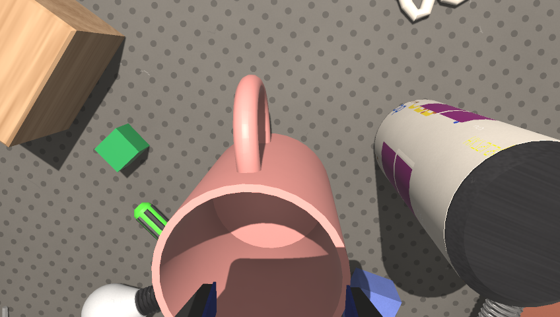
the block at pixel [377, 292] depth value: 25 cm
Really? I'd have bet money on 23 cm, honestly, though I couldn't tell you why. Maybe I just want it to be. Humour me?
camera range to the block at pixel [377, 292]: 25 cm
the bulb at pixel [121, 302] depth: 26 cm
